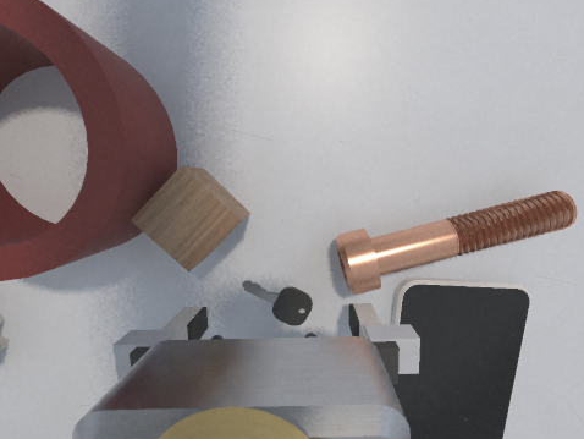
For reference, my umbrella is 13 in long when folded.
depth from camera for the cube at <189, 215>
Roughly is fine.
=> 5 in, roughly.
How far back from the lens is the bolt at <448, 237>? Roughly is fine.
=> Its depth is about 5 in.
